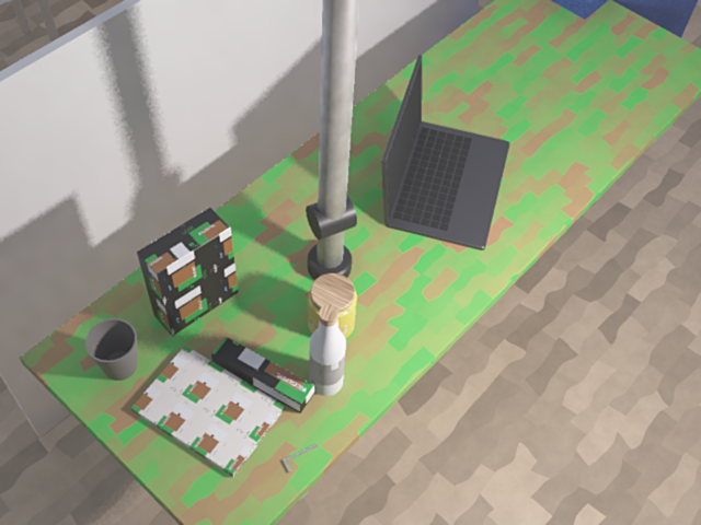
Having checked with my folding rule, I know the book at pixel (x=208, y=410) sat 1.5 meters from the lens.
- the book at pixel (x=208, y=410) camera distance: 1.5 meters.
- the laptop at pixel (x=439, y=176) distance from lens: 1.8 meters.
